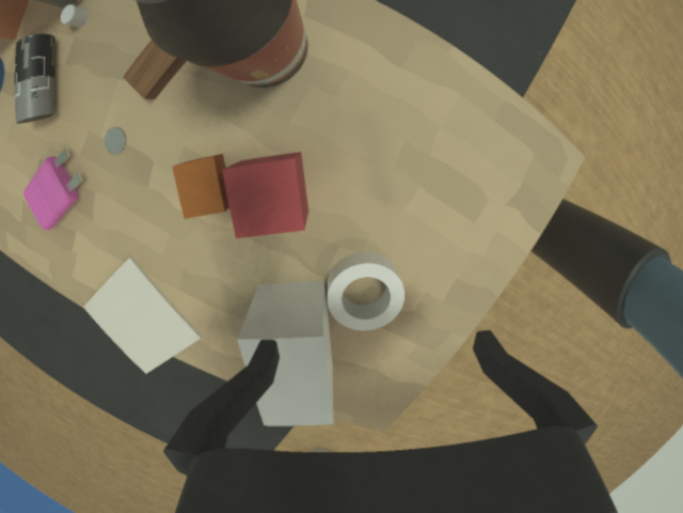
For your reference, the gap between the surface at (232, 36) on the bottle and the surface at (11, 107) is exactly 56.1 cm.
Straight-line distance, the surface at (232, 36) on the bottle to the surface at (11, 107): 56.1 cm.
